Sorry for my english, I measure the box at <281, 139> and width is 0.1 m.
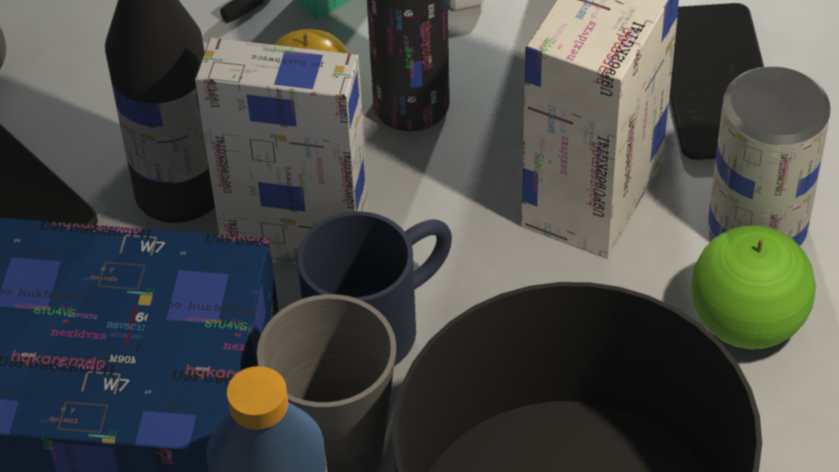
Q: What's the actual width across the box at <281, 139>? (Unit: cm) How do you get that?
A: True span = 10.0 cm (from the question)
There's nothing to calculate: the width is 10.0 cm.
